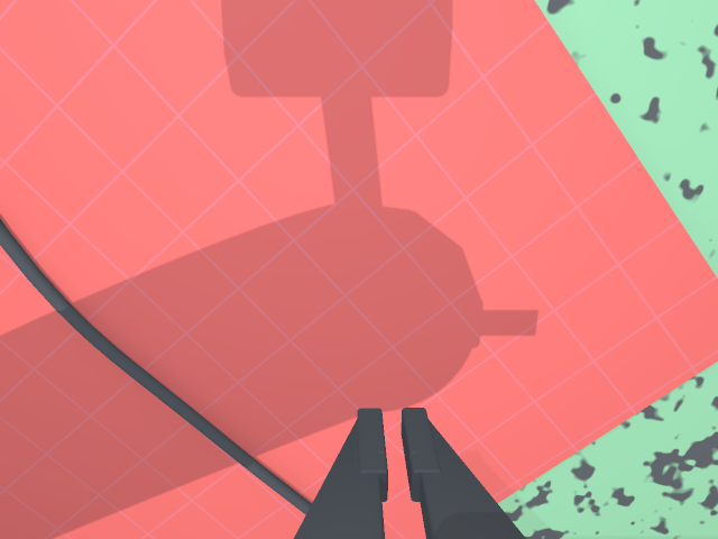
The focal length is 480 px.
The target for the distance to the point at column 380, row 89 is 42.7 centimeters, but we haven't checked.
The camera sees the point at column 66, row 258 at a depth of 16.3 centimeters.
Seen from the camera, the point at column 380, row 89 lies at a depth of 14.8 centimeters.
